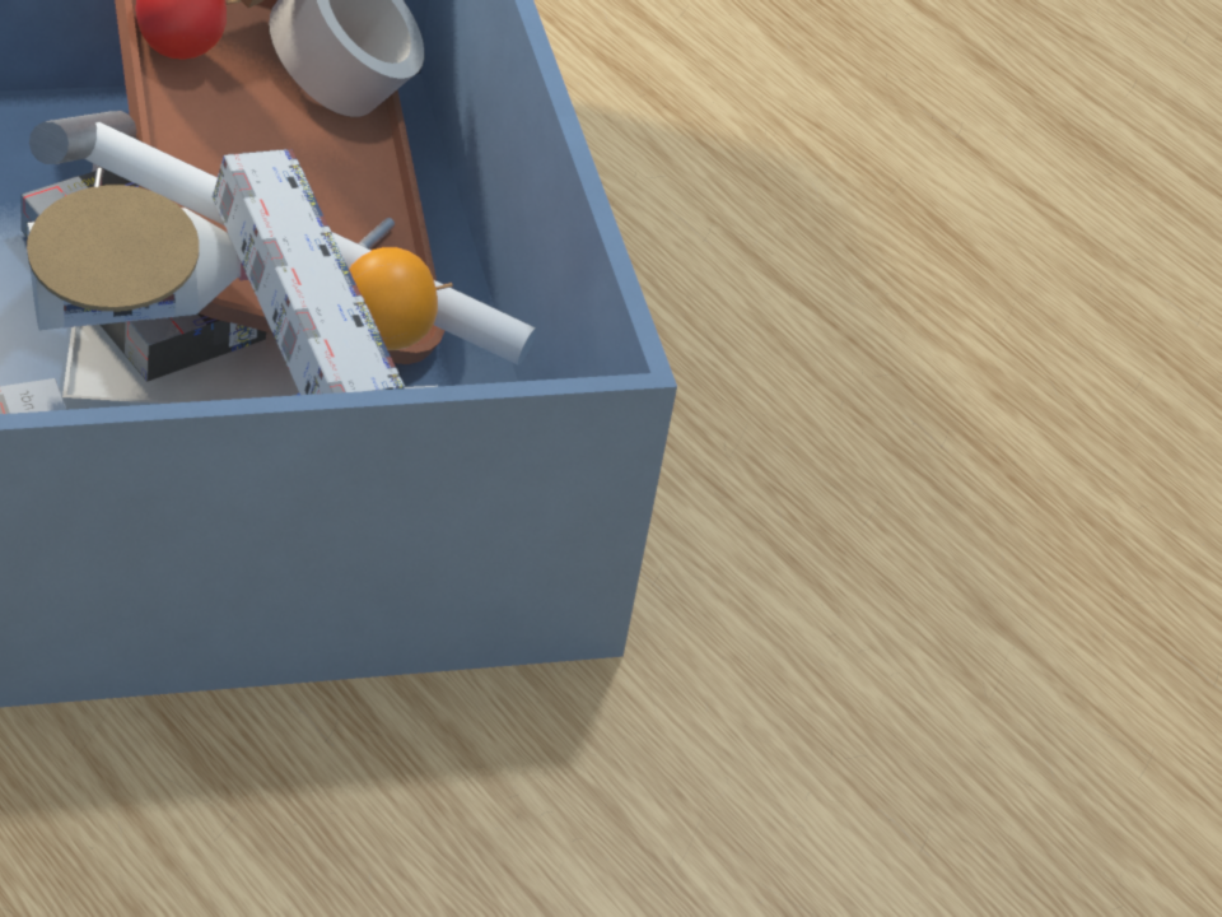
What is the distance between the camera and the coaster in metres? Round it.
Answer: around 1.8 m
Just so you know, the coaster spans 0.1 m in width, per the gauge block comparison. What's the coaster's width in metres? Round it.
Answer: 0.1 m
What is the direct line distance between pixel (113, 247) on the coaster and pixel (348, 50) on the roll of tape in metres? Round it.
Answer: around 0.3 m
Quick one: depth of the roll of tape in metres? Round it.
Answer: around 2 m
